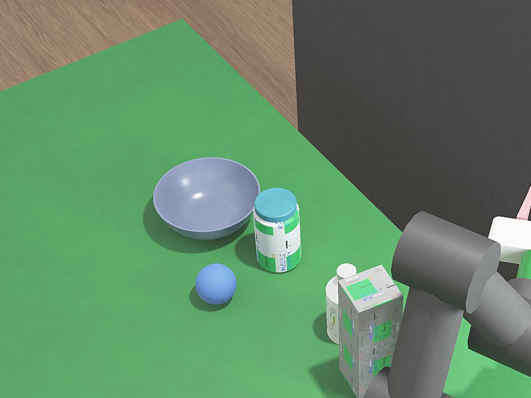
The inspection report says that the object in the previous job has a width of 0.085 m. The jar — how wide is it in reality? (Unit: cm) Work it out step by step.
Depth ≈ 198.6 cm
Opposite edges: (255, 231), (299, 228)
Size in pixels = √((299 − 255)² + (231 − 228)²) = 44 px
Focal length ≈ 1220 px
True size = depth × size in pixels ÷ focal length = 198.6 × 44 ÷ 1220 = 7.2 cm
